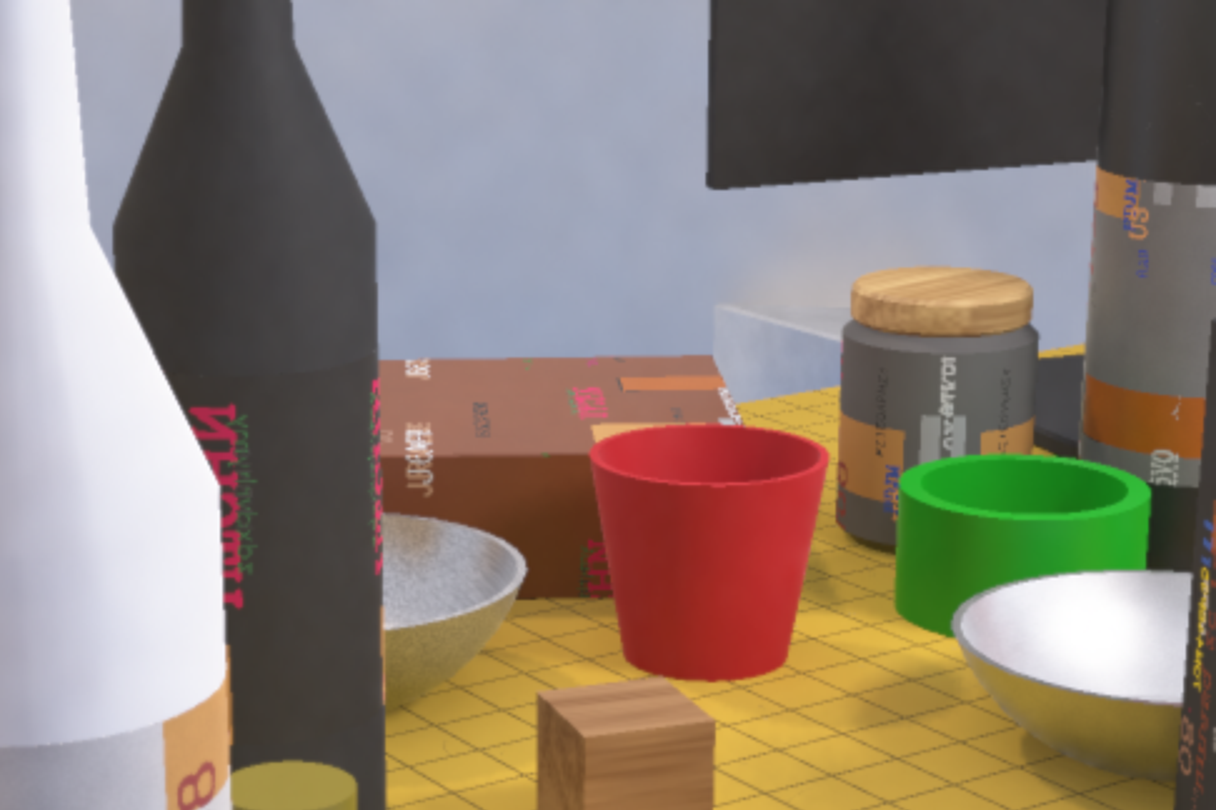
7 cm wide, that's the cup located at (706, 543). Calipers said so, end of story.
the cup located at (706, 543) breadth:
7 cm
